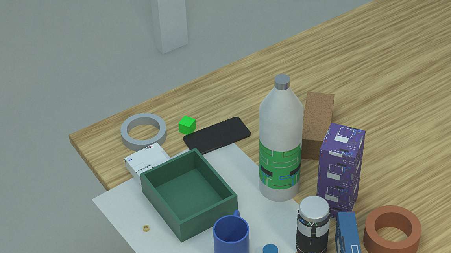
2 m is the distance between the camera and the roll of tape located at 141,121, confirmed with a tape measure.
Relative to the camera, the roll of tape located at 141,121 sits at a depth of 2 m.
